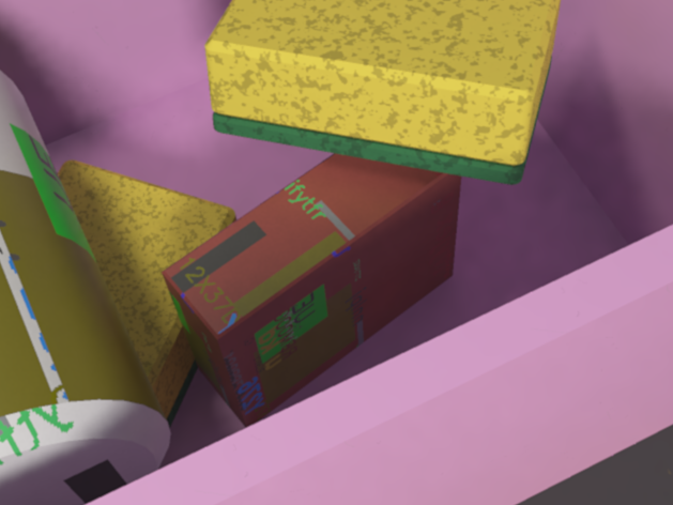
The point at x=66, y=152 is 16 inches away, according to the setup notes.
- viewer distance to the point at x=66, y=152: 16 inches
